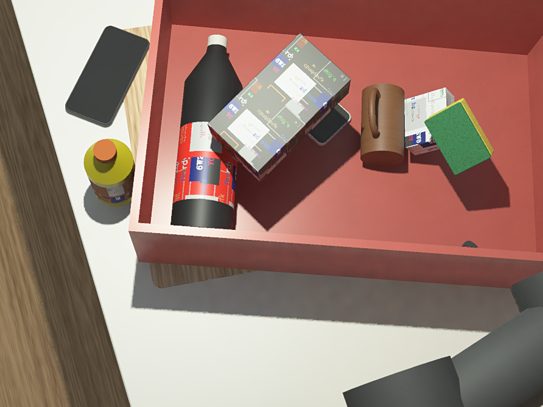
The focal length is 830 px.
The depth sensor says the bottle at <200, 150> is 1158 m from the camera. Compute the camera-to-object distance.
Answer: It looks closer to 1158mm, so I'd double-check that 1158 m.
